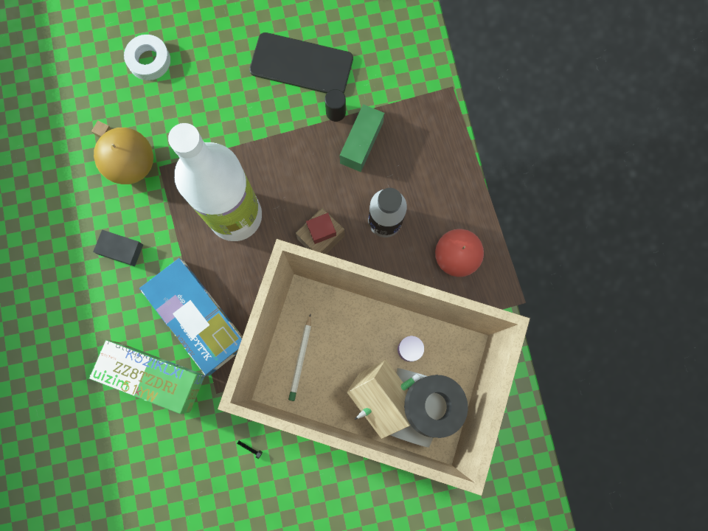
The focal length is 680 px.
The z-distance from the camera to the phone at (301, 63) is 39 inches.
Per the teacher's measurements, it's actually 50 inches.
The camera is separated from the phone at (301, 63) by 50 inches.
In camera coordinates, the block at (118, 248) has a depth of 47 inches.
